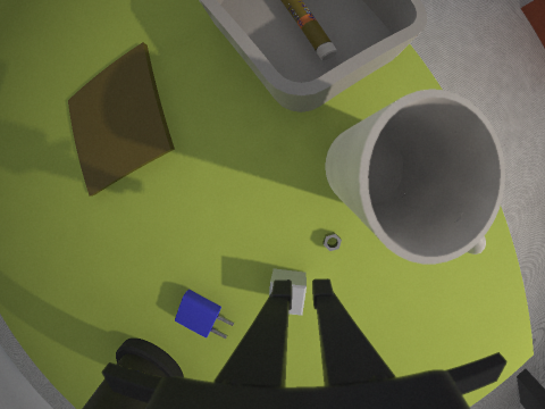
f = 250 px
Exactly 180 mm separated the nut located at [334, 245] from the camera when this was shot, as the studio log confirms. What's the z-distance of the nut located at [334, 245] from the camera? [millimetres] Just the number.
180

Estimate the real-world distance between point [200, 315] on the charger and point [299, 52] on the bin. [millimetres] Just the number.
215

